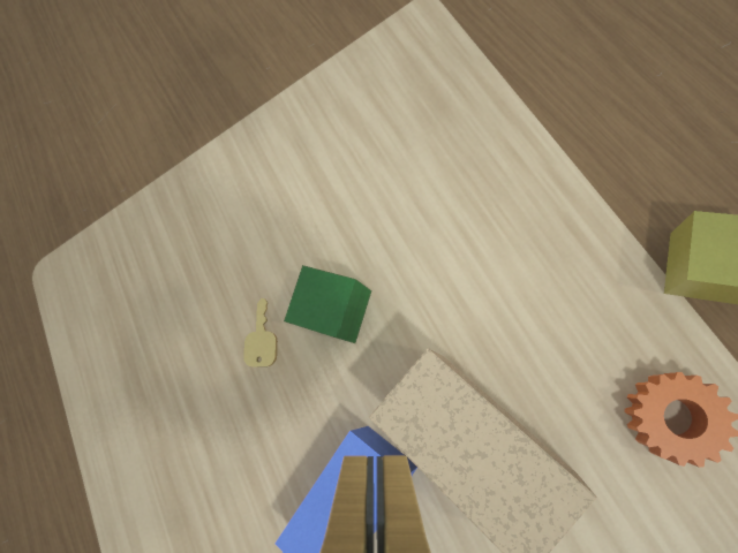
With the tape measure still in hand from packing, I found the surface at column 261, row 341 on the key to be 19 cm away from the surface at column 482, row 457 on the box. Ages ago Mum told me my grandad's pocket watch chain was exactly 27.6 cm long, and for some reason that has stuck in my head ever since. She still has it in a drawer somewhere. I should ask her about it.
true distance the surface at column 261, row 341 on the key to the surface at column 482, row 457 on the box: 19 cm
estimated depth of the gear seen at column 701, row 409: 25 cm
